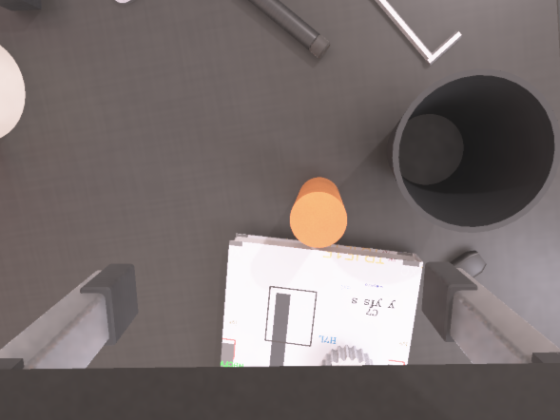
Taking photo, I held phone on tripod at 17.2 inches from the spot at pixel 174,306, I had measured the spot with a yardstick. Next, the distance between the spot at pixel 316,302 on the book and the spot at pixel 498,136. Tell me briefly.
8.6 inches

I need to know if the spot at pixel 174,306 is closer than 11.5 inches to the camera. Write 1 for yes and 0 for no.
0

